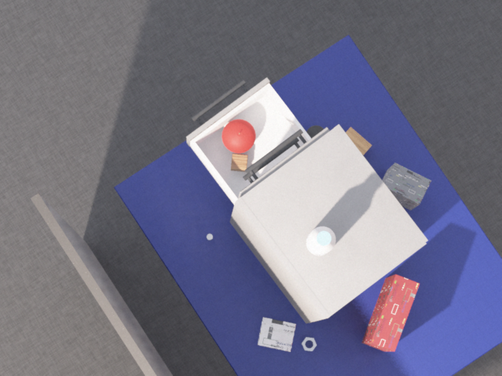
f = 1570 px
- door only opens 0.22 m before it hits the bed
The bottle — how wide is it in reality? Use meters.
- 0.06 m
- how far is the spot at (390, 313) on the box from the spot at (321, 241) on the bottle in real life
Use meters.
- 0.52 m
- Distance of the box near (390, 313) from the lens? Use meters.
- 3.66 m
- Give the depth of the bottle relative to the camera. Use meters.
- 3.22 m
